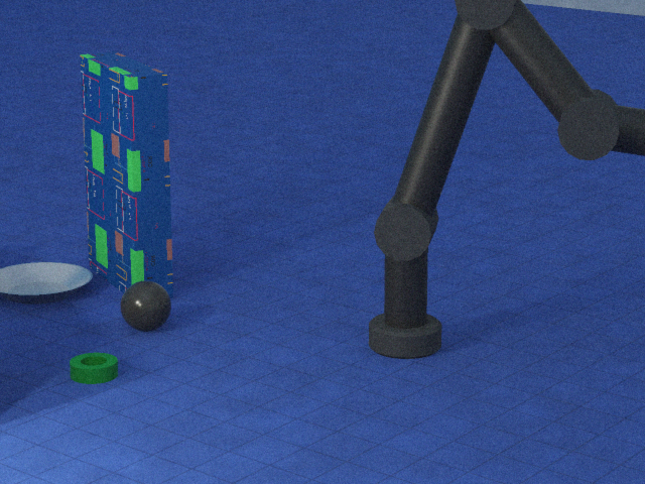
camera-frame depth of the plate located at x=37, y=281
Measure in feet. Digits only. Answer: 7.7
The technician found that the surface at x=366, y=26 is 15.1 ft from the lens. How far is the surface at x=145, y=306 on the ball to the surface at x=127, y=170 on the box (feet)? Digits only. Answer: 0.7
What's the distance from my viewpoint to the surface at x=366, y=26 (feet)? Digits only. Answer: 15.1
